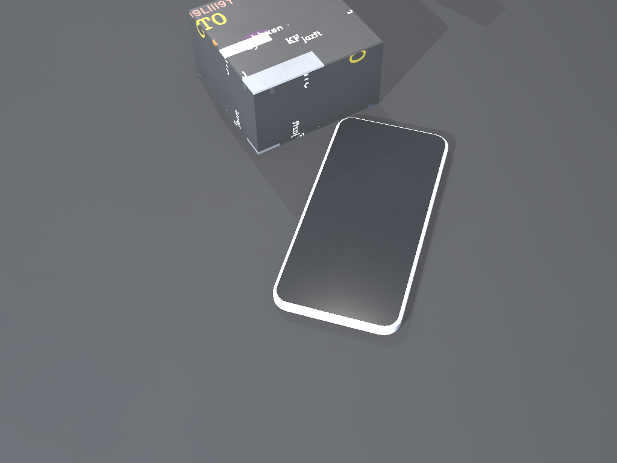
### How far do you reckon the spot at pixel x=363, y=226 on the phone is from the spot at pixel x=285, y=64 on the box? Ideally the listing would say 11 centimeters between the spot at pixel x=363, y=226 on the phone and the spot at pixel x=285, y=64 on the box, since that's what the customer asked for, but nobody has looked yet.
From the spot at pixel x=363, y=226 on the phone to the spot at pixel x=285, y=64 on the box it is 11.5 centimeters.

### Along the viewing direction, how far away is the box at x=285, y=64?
The range from the camera to the box at x=285, y=64 is 53.5 centimeters.

